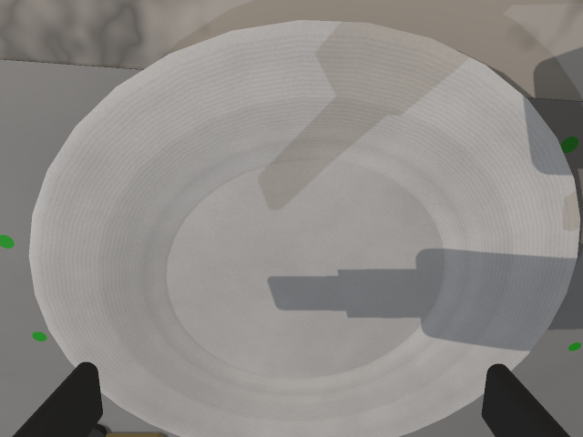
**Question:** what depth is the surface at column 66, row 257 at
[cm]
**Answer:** 13.5 cm

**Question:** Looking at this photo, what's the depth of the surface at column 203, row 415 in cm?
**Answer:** 18.7 cm

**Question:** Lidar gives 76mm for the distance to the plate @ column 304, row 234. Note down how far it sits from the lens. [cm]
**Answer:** 7.6 cm

